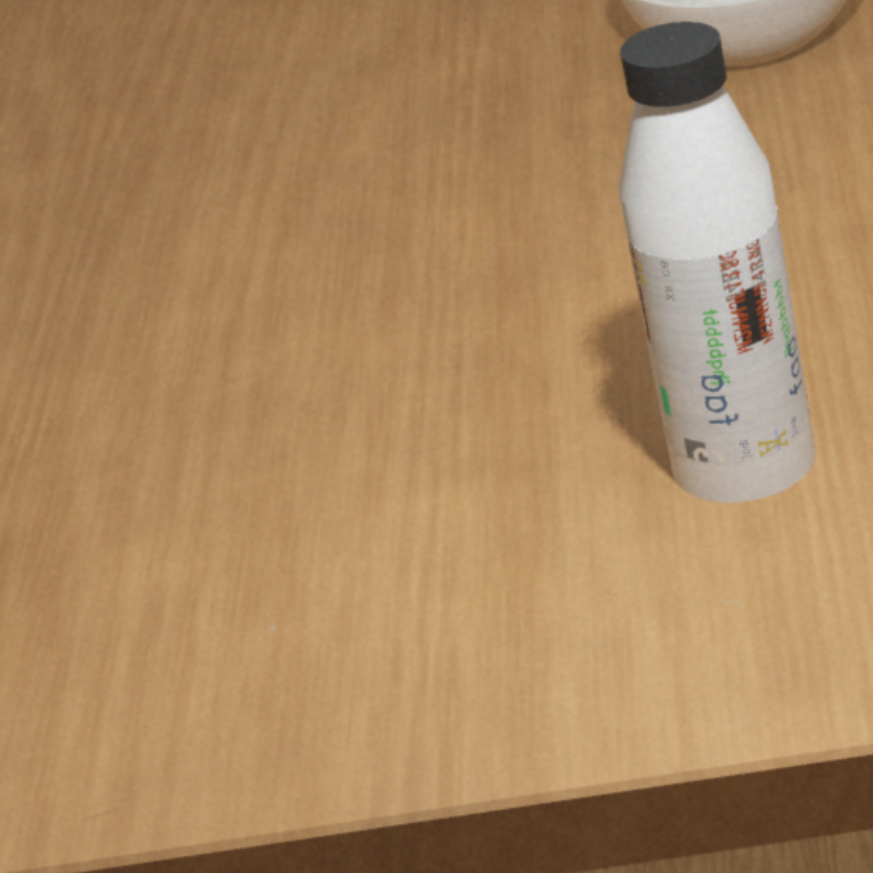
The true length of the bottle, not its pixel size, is 15 cm.
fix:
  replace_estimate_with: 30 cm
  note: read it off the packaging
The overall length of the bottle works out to 30 cm.
